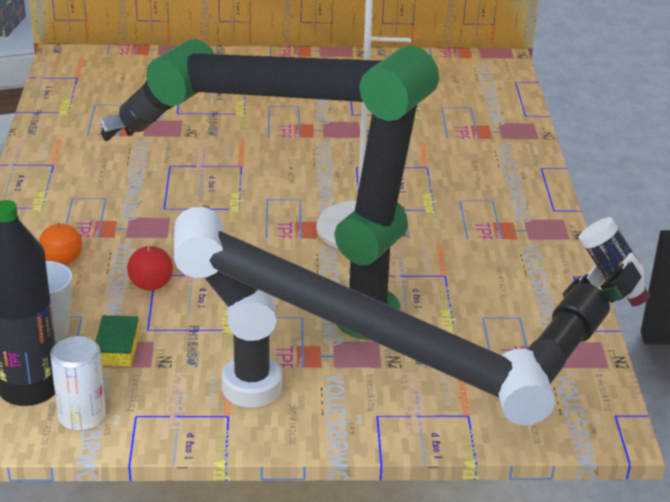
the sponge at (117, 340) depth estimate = 7 ft
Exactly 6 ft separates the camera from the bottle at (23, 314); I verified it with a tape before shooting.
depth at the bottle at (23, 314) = 6 ft
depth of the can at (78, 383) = 6 ft
